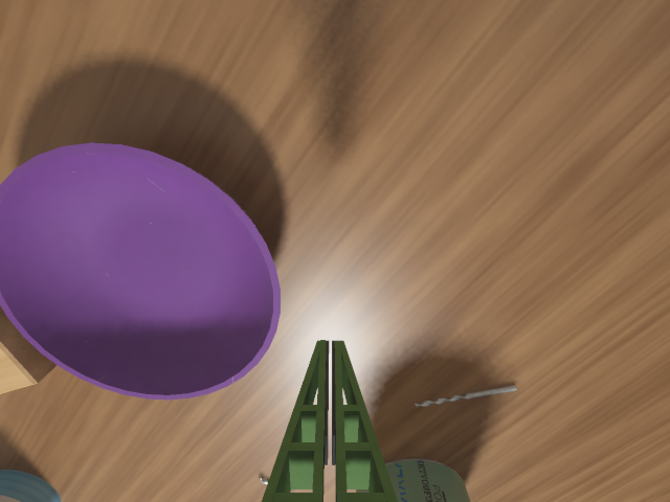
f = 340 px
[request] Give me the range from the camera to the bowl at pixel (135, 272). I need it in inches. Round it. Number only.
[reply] 6
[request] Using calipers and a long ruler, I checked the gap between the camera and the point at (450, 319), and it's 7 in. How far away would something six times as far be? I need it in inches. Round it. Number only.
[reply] 42
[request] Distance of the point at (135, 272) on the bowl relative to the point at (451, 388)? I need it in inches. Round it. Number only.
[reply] 7
